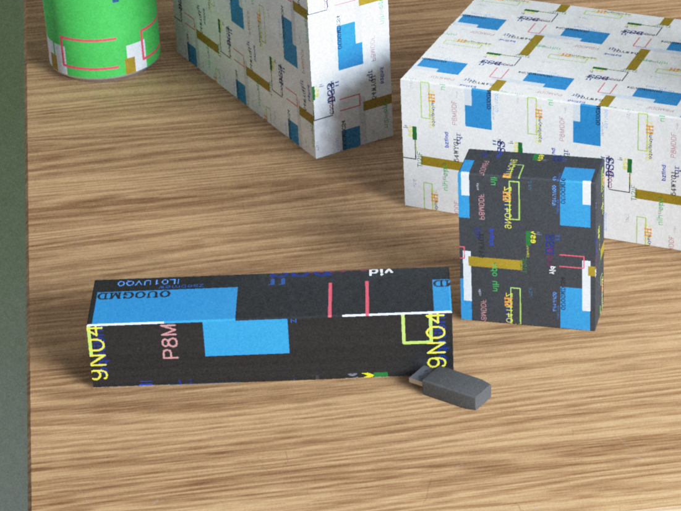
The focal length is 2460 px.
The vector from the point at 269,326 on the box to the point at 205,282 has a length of 0.05 metres.
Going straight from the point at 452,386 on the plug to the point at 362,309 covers 0.06 metres.
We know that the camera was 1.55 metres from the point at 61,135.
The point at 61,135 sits 1.55 metres from the camera.
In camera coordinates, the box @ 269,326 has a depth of 1.27 metres.
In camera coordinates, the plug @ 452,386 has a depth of 1.26 metres.
